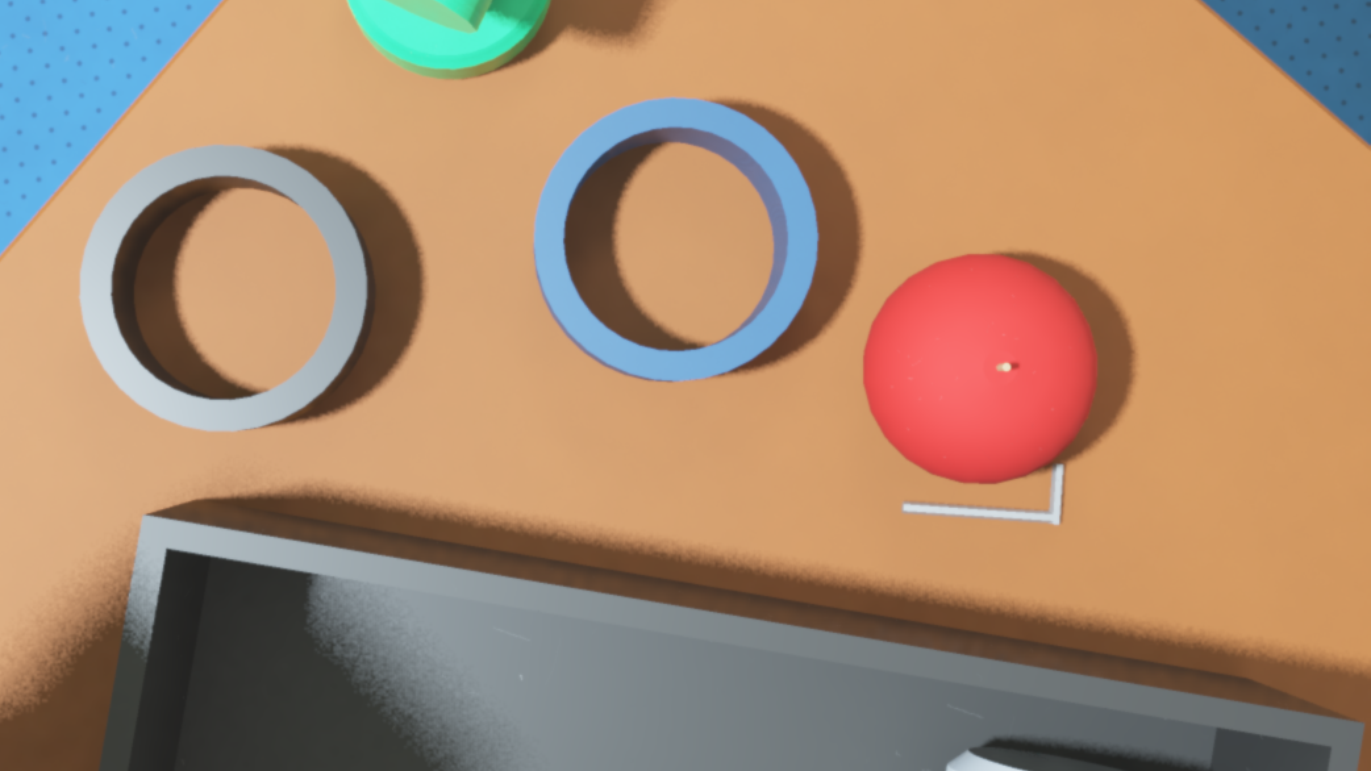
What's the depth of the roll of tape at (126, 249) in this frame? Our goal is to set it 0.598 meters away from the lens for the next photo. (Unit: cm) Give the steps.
Physical size ~ 9.9 cm
Endpoints: (80, 288), (374, 288)
Size in the image = 374 - 80 = 294 px
Focal length ~ 2400 px
Distance = focal length * physical size / size in the image = 2400 * 9.9 / 294 = 80.8 cm
